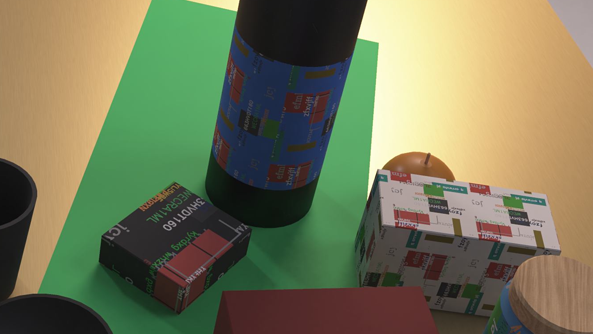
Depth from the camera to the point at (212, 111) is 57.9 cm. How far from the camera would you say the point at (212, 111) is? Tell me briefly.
Based on your figure, 57.9 cm.
